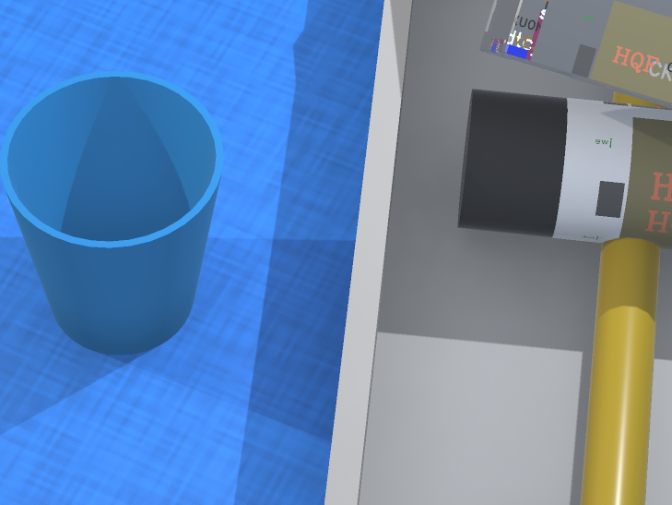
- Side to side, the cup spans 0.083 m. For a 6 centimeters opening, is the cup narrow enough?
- No.
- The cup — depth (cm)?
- 93.1 centimeters.
